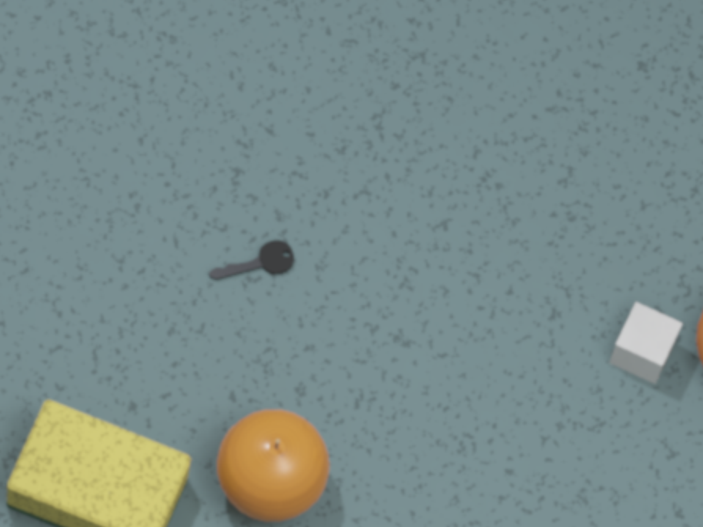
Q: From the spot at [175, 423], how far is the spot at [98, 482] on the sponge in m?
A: 0.08
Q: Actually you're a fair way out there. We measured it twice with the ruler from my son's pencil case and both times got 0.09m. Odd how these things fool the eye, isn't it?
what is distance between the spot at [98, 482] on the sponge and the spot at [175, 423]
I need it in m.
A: 0.09
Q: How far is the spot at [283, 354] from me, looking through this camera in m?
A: 3.49
